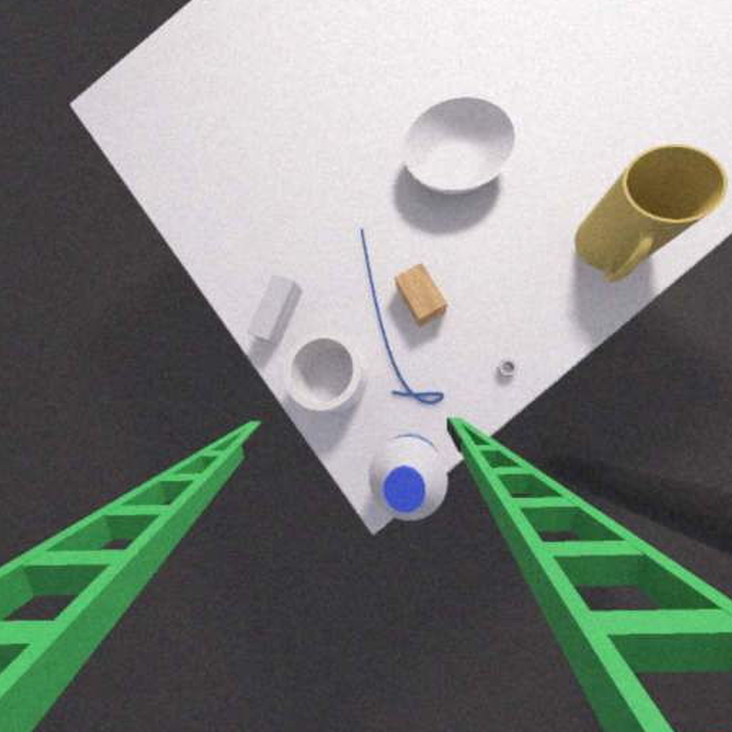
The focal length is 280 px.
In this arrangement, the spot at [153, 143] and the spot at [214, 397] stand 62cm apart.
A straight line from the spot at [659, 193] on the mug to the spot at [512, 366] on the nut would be 18.2cm long.
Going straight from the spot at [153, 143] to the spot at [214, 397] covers 62cm.
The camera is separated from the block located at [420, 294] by 25.7cm.
